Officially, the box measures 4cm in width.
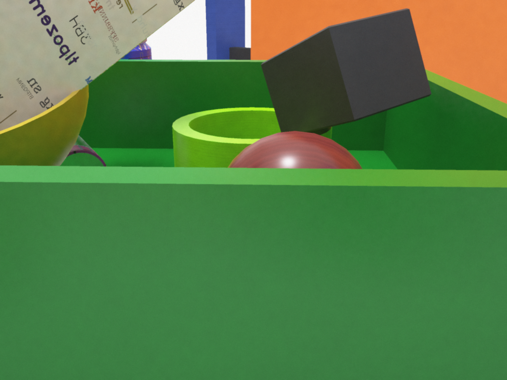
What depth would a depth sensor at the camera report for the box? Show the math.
Physical span ≈ 4.0 cm (your figure)
Edge pixels: (332, 25), (356, 120)
Apparent span = sqrt((356 - 332)^2 + (120 - 25)^2) = 98 px
Focal length ≈ 500 px
Distance = focal length * physical span / apparent span = 500 * 4.0 / 98 = 20.4 cm
